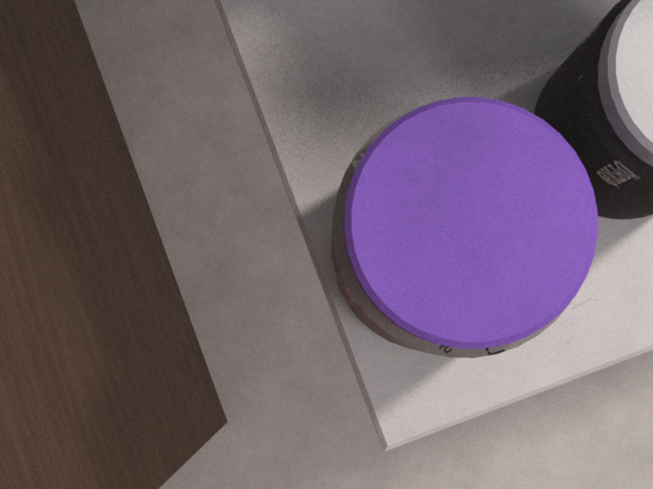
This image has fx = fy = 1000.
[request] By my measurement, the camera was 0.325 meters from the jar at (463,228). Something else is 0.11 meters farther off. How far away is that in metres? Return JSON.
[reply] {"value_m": 0.435}
